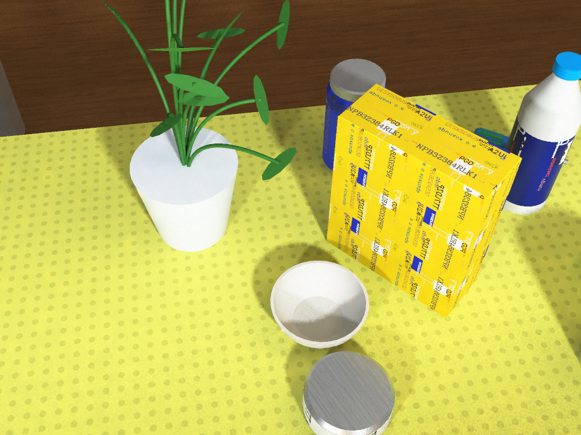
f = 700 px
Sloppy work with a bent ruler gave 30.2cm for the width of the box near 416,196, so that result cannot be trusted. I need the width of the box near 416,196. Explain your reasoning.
Distance from the camera ≈ 70.1 cm
Endpoints: (334, 161), (490, 241)
Apparent span = √((490 − 334)² + (241 − 161)²) = 175 px
True span = distance from the camera × apparent span / focal length = 70.1 × 175 / 700 = 17.5 cm
